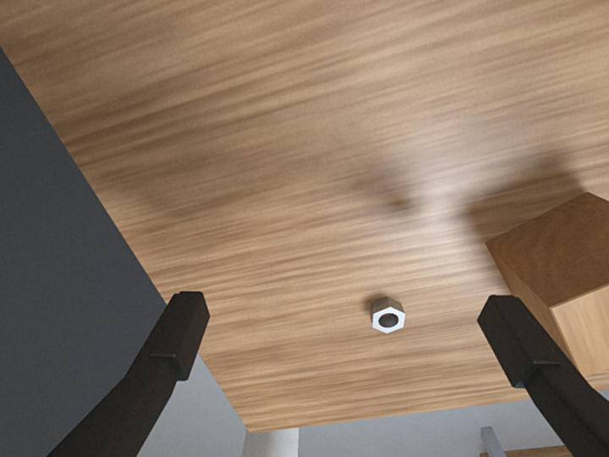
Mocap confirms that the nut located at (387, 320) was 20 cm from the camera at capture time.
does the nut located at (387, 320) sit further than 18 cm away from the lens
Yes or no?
Yes.

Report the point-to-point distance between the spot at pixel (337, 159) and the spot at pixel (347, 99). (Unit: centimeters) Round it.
3 cm.

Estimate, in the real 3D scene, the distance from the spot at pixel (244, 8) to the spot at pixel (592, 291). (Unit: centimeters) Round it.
19 cm.

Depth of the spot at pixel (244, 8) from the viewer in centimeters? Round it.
12 cm.

